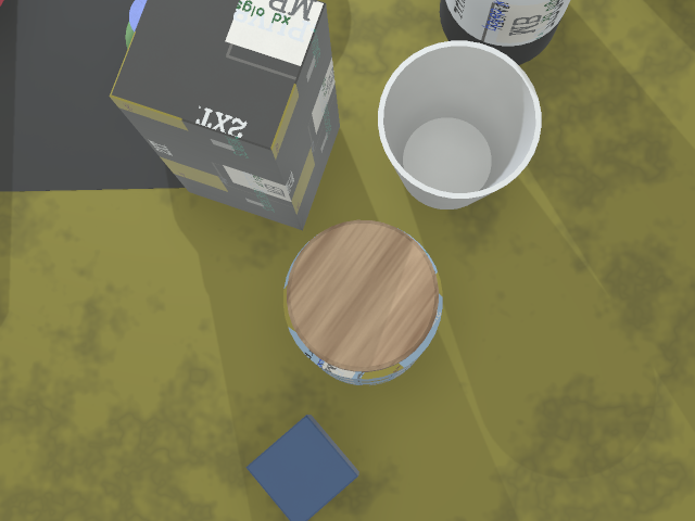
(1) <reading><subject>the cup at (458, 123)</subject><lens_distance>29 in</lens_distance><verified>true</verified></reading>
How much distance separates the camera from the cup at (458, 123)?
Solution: 29 in
